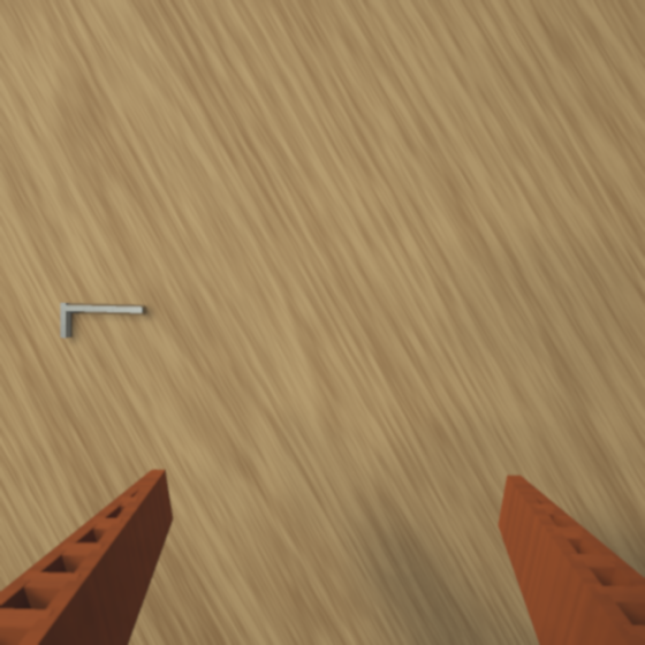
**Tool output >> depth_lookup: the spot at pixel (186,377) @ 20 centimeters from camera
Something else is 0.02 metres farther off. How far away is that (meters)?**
0.22 metres.

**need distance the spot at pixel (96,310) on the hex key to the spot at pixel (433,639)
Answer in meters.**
About 0.207 metres.

